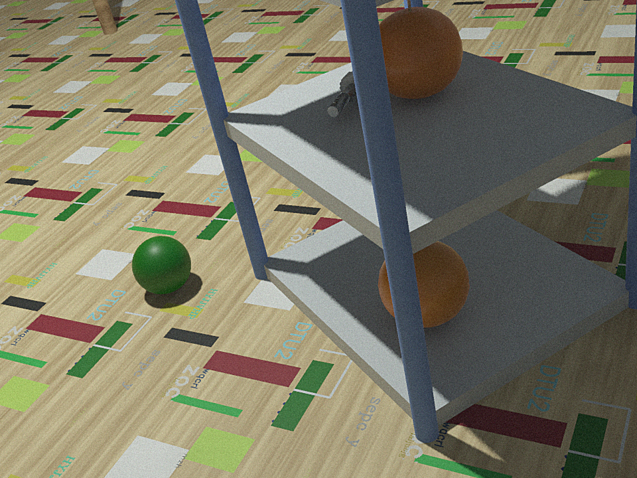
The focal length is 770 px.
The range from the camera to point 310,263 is 730 millimeters.
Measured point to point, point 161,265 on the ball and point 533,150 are 367 millimeters apart.
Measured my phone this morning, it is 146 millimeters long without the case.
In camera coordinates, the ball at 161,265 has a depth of 725 millimeters.
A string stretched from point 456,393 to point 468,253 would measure 171 millimeters.
